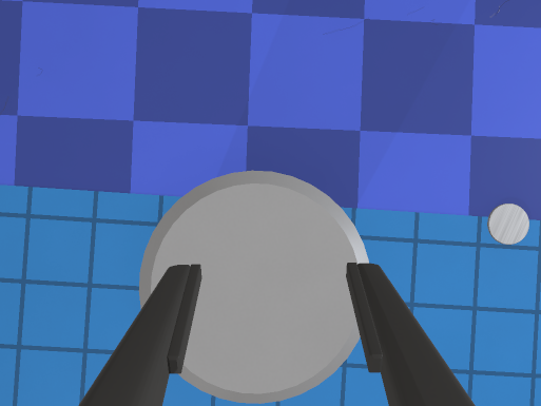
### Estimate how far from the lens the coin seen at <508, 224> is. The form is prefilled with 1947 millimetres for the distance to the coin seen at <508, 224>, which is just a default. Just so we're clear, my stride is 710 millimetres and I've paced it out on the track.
270 millimetres

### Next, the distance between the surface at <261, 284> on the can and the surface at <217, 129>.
141 millimetres

